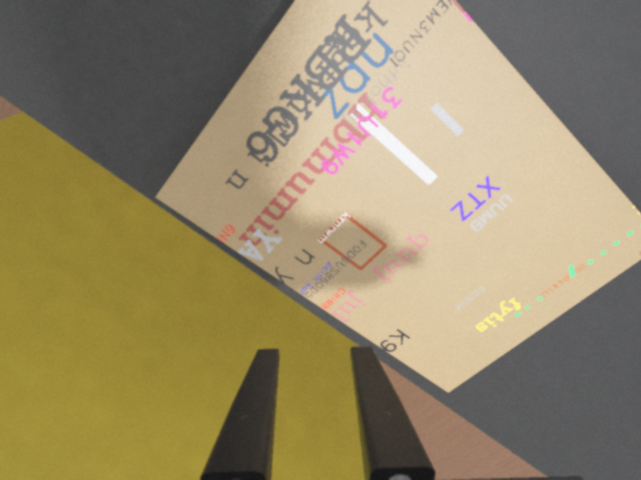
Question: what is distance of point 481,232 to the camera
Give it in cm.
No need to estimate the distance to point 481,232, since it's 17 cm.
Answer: 17 cm

